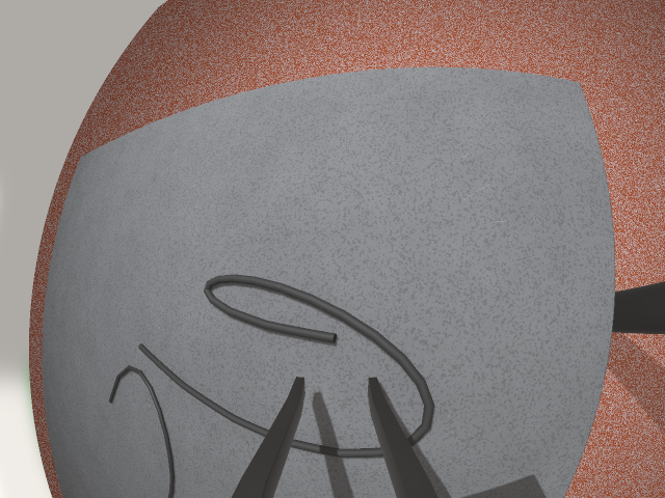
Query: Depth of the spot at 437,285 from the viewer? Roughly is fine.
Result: 7 inches
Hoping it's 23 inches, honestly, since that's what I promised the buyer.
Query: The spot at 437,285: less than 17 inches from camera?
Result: yep
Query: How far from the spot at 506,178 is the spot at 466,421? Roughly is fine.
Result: 6 inches
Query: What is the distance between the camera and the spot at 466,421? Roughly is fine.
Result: 5 inches
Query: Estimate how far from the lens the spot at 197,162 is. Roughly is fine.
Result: 11 inches
